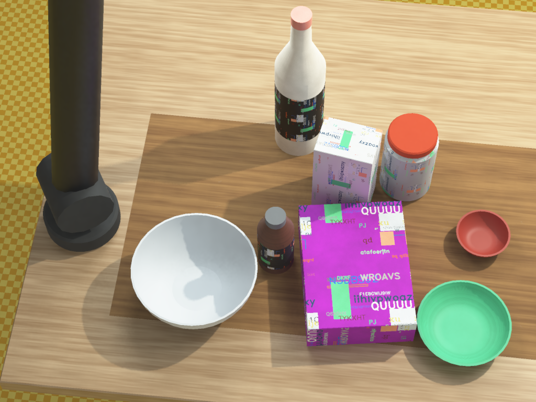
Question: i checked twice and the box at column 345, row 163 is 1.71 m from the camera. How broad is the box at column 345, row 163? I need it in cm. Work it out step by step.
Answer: Distance from the camera = 171.0 cm, as given
Endpoints: (313, 160), (377, 168)
Span in pixels = sqrt((377 - 313)^2 + (168 - 160)^2) = 64 px
Focal length: about 1170 px
Real span = distance from the camera * span in pixels / focal length = 171.0 * 64 / 1170 = 9.4 cm
